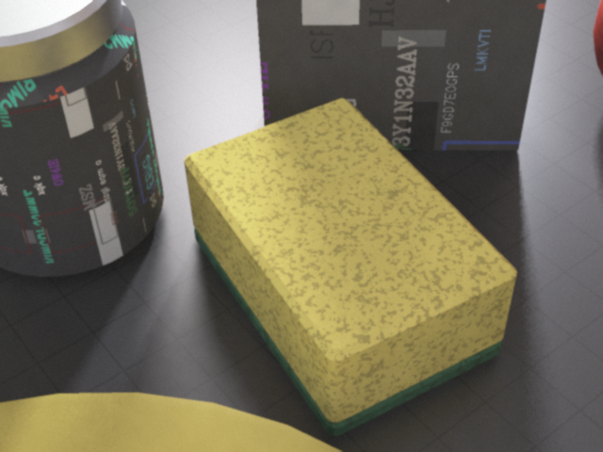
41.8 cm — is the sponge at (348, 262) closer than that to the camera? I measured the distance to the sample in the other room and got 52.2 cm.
yes
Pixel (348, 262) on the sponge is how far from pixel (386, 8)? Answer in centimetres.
9.8 cm
